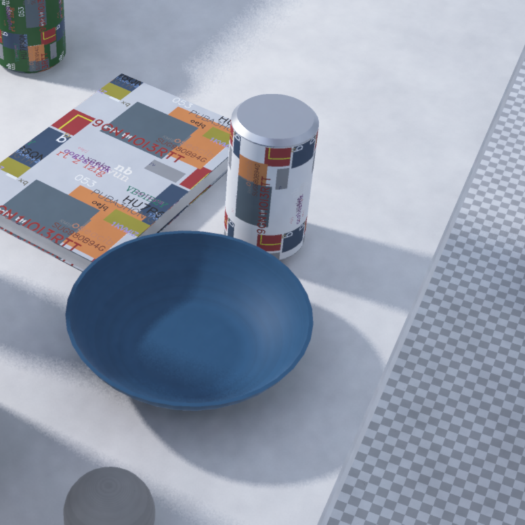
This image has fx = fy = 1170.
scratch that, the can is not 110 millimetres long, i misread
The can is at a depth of 868 millimetres.
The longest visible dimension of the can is 120 millimetres.
